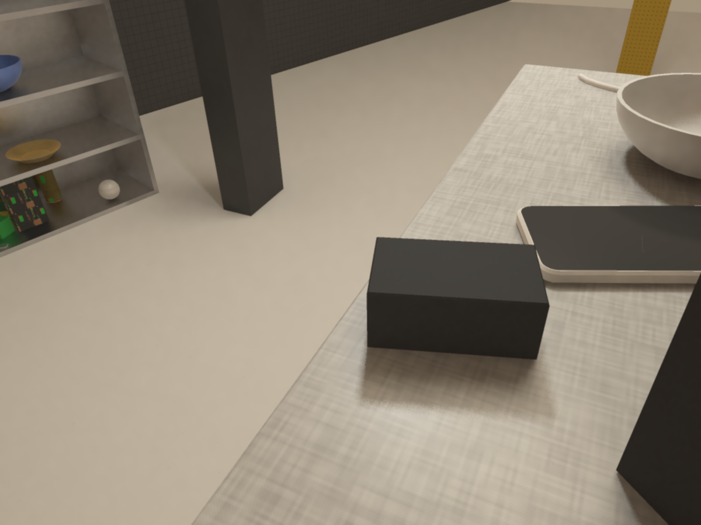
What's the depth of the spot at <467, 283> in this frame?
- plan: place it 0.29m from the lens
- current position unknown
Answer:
Estimated at 0.238m.
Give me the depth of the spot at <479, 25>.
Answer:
It's roughly 3.834m from the lens.
